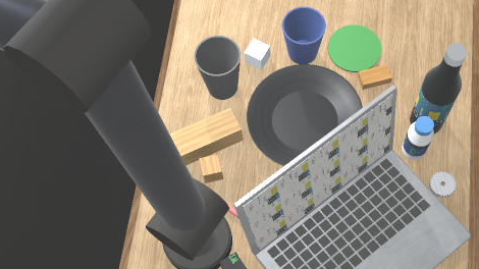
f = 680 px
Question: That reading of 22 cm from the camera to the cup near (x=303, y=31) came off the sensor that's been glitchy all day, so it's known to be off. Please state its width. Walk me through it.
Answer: Distance ~ 123.2 cm
Edge pixels: (284, 35), (322, 35)
Size in pixels = 322 - 284 = 38 px
True size = distance * size in pixels / focal length = 123.2 * 38 / 680 = 6.9 cm
